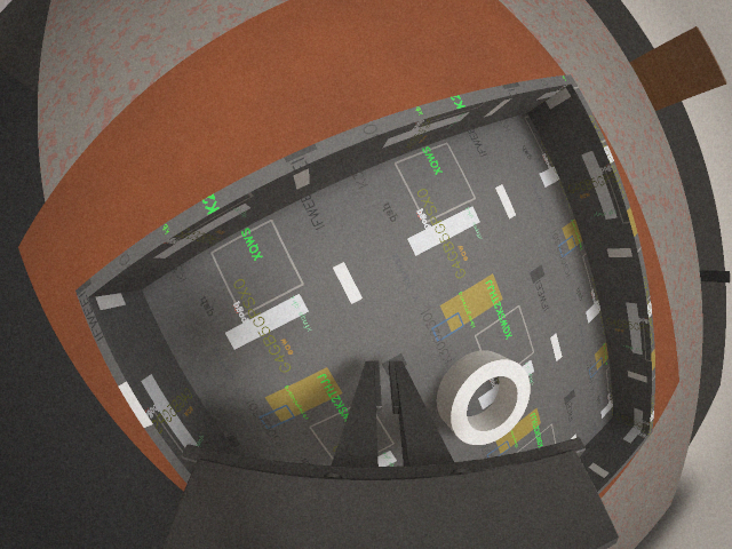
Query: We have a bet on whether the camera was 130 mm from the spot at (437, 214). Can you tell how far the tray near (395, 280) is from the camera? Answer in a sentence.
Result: It's 144 mm away.
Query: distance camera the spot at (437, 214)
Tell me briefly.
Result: Depth: 146 mm.
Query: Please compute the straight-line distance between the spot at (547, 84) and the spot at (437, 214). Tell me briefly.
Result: About 93 mm apart.
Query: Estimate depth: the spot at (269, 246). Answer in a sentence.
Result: It's roughly 133 mm from the lens.
